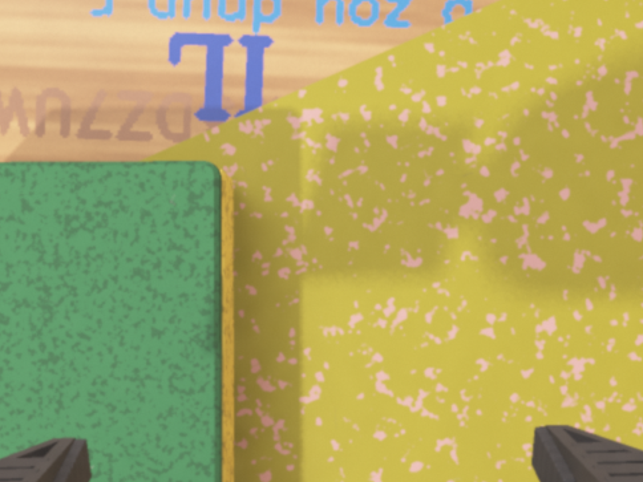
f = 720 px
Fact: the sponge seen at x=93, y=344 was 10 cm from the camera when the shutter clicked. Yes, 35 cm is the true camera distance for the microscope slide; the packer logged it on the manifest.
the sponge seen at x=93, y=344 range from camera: 10 cm
